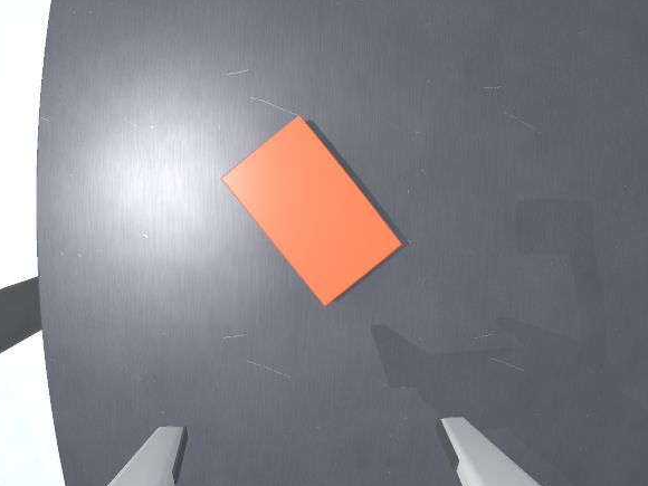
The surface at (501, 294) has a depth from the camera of 365 mm.
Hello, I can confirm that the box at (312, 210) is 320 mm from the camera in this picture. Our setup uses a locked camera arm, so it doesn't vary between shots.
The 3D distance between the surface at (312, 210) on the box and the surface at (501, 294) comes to 175 mm.
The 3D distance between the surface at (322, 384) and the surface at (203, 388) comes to 96 mm.
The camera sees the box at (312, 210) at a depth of 320 mm.
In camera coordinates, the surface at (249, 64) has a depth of 333 mm.
